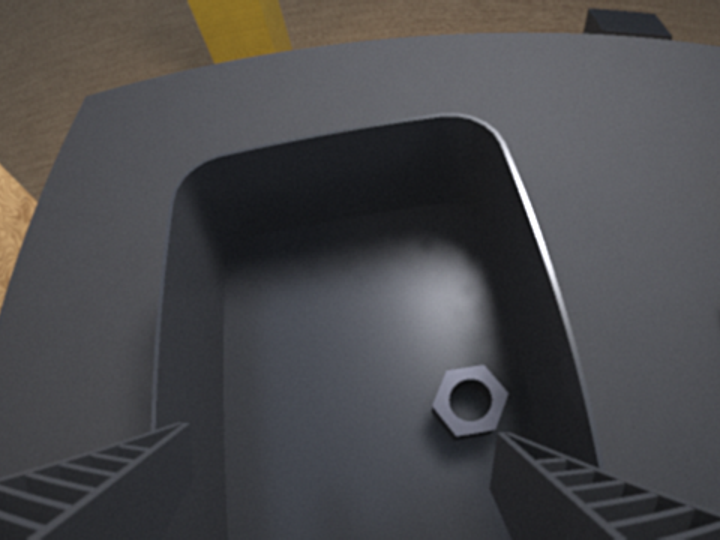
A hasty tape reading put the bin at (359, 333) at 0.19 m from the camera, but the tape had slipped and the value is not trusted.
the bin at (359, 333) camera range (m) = 0.254
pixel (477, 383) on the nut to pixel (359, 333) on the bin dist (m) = 0.07
